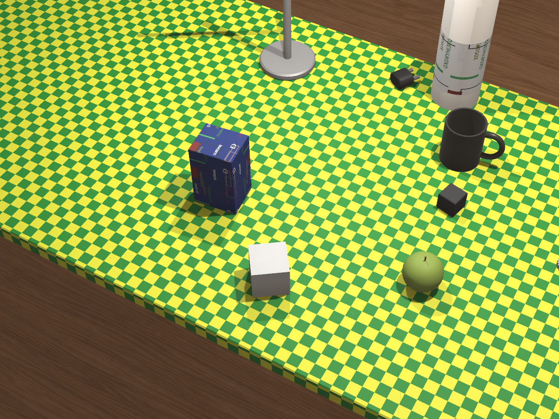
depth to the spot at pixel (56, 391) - 209 cm
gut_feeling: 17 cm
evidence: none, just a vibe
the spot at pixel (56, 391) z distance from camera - 209 cm
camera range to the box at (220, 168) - 141 cm
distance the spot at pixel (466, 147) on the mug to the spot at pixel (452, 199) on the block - 10 cm
